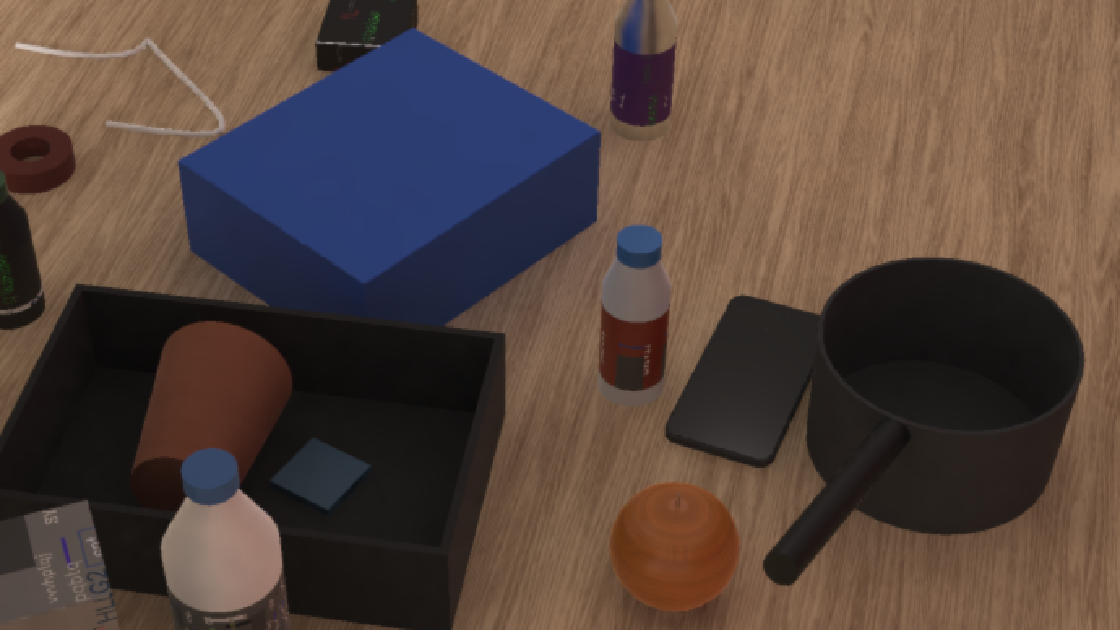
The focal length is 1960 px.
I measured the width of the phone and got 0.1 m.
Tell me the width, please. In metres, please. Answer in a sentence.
You said it's 0.1 m.
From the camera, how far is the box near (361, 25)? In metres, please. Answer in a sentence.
That's 2.14 m.
